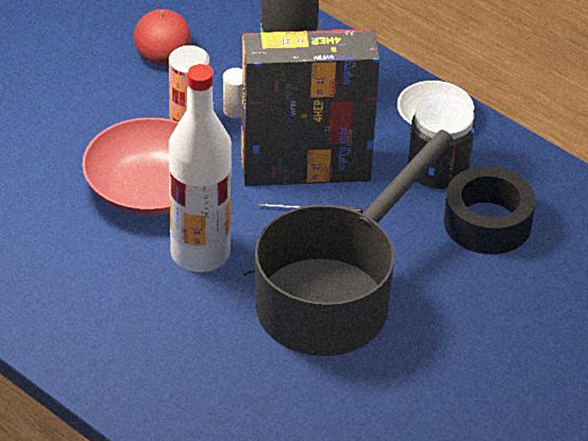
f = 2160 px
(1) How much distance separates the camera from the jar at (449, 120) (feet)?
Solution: 9.2
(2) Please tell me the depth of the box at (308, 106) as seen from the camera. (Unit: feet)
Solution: 9
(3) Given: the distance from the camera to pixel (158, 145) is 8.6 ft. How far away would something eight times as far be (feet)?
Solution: 68.8
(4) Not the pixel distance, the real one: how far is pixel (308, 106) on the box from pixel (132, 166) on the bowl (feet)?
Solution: 0.8
